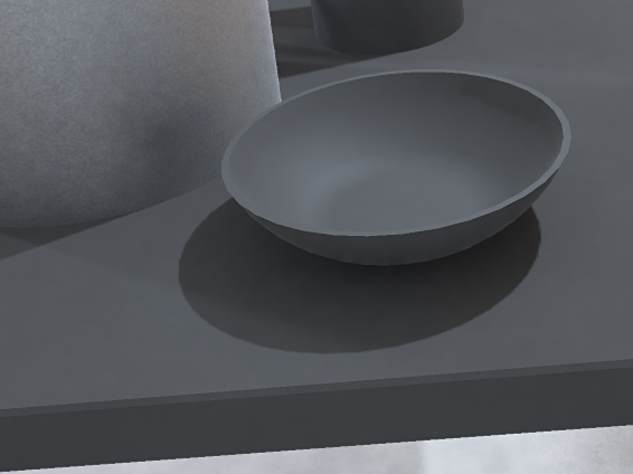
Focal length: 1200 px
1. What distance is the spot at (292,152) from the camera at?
535 millimetres
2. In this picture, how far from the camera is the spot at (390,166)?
543 millimetres
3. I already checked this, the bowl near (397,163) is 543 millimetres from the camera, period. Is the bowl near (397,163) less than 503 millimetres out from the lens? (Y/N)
N
